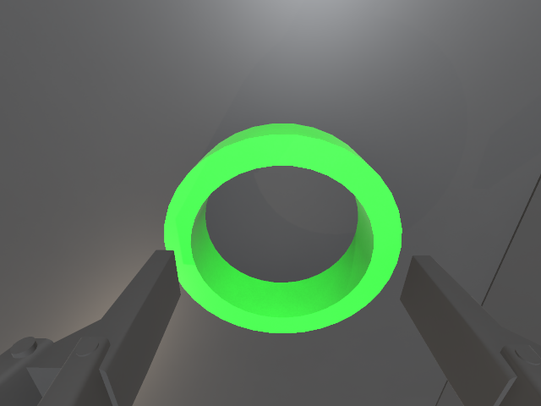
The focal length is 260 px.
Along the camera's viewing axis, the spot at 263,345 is 17.2 cm out.
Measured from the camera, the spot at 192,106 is 11 cm away.
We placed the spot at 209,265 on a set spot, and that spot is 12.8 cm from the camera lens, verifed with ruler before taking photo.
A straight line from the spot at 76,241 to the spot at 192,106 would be 9.8 cm long.
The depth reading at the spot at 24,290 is 15.8 cm.
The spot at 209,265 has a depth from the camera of 12.8 cm.
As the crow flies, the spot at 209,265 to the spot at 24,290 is 12.2 cm.
